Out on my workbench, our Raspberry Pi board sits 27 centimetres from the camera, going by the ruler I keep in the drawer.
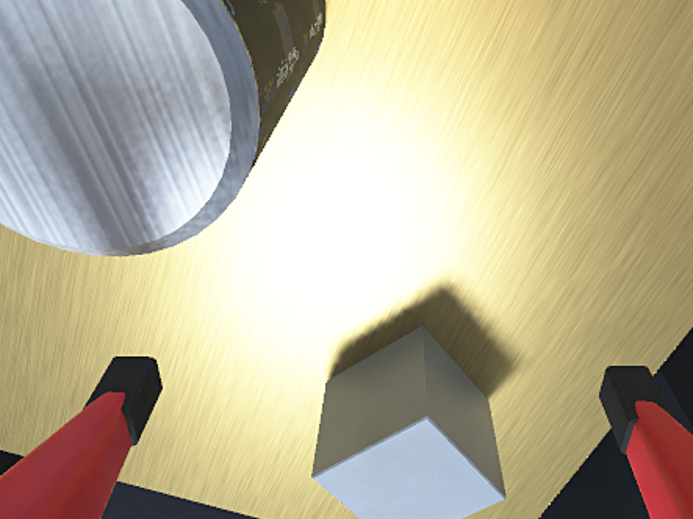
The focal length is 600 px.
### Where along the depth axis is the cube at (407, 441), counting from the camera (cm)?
23.5 cm

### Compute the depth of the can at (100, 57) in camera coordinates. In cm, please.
10.3 cm

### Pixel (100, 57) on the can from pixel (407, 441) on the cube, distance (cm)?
18.1 cm

